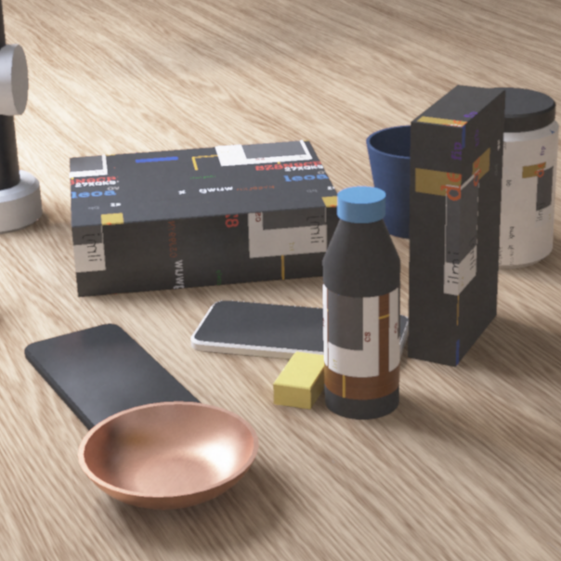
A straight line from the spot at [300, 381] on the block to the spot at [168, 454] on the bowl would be 10.8 centimeters long.
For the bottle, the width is 4.8 centimeters.
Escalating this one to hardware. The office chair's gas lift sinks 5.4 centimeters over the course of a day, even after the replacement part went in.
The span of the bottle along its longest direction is 15.2 centimeters.
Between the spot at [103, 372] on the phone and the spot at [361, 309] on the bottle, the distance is 19.7 centimeters.
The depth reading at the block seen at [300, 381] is 91.9 centimeters.
